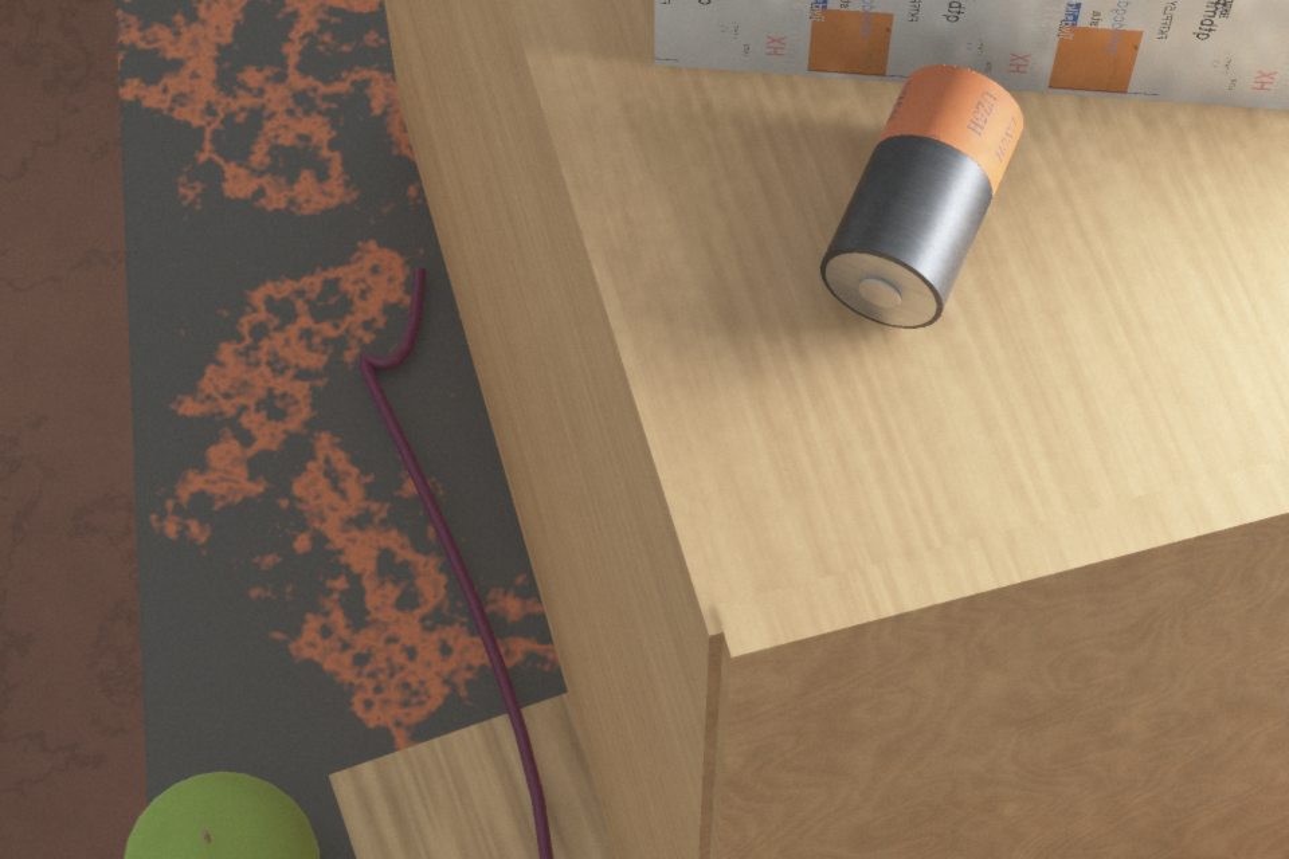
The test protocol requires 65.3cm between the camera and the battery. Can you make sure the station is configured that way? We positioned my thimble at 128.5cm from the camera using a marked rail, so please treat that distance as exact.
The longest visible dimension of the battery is 6.8cm.
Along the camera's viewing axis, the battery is 64.9cm out.
